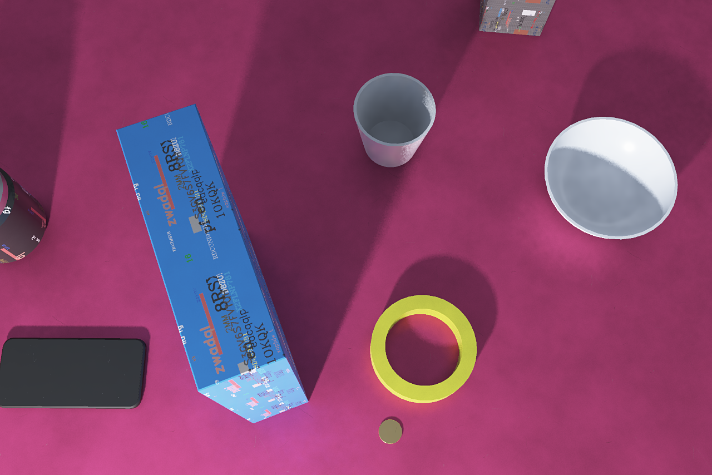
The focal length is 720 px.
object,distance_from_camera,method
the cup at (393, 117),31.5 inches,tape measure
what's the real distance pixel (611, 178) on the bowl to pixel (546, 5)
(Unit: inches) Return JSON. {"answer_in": 8}
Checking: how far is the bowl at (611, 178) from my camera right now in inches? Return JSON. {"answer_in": 30.9}
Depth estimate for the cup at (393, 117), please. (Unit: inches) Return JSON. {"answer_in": 31.5}
